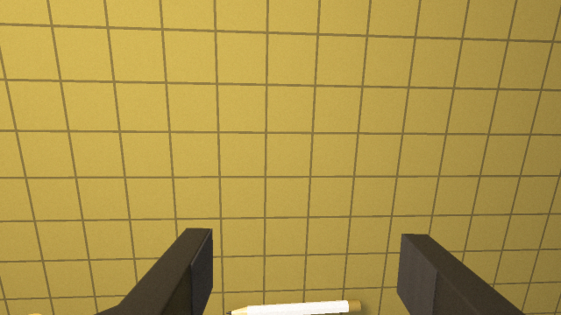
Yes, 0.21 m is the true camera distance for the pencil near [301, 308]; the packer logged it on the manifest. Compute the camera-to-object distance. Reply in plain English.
The depth is 0.21 m.

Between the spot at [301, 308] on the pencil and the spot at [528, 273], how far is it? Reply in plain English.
0.152 m

